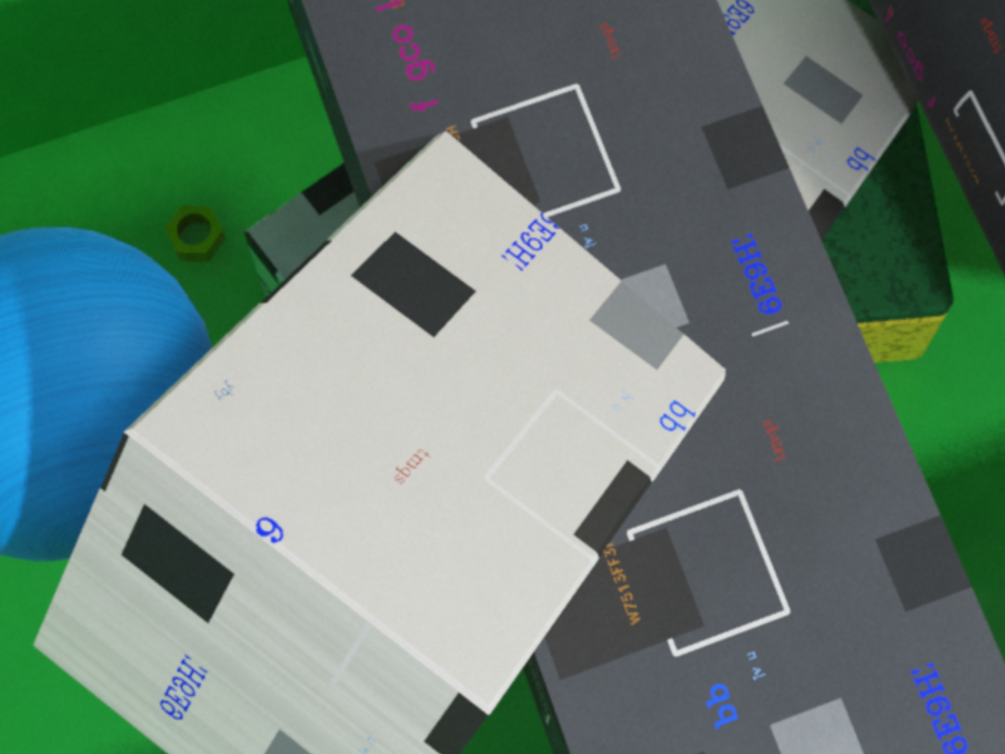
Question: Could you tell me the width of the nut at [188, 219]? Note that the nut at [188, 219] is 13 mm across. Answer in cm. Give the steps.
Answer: Actual span = 1.3 cm (as stated)
There's nothing to calculate: the width is 1.3 cm.
